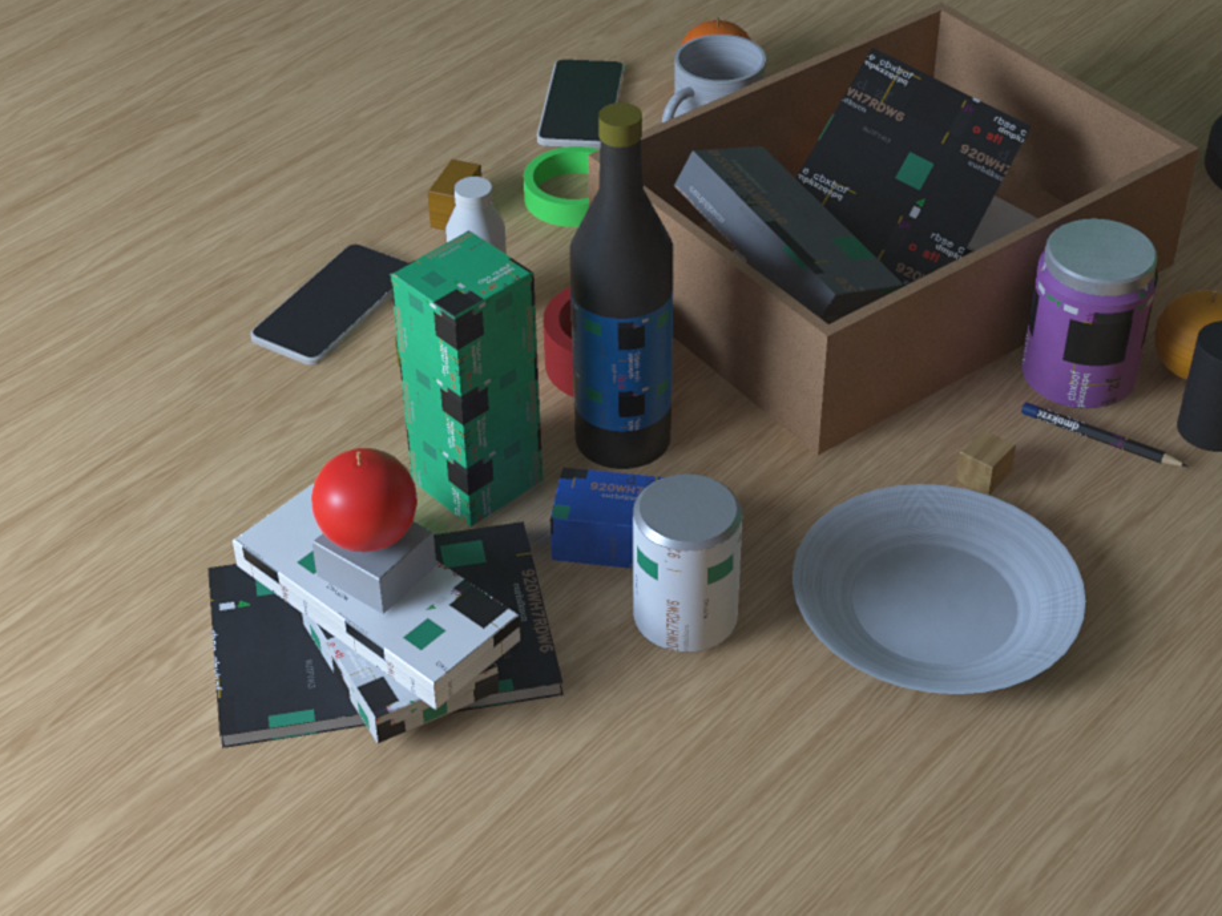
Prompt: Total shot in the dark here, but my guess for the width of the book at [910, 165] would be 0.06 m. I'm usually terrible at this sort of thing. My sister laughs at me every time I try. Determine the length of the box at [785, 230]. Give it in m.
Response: 0.19 m

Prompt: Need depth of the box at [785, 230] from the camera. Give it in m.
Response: 1.57 m

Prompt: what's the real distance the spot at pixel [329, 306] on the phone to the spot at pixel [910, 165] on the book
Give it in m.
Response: 0.5 m

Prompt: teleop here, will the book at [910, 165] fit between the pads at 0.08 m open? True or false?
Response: False

